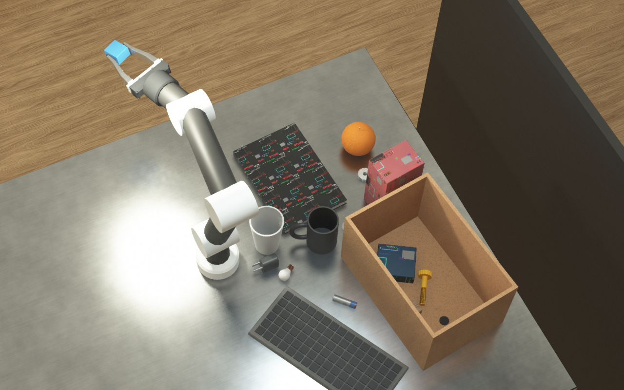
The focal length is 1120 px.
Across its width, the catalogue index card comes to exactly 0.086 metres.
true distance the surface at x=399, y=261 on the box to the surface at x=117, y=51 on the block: 0.72 metres
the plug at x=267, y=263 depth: 2.3 metres
